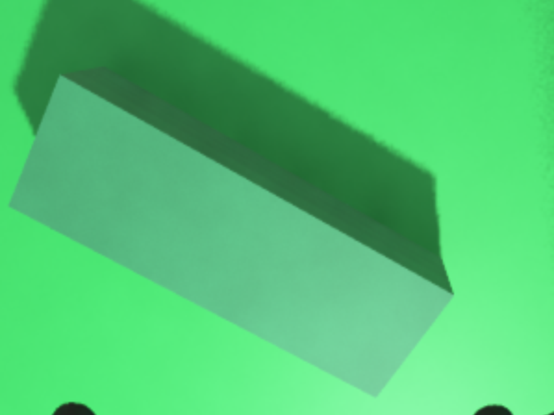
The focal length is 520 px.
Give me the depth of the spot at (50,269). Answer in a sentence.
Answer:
That's 9.9in.
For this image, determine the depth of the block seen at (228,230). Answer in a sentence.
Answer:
I'd estimate 7.7in.
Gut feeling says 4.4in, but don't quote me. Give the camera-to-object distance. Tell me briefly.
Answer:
Estimated at 7.7in.
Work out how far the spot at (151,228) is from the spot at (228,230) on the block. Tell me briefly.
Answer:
About 1.2in.
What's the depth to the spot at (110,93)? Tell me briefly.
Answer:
Maybe 7.5in.
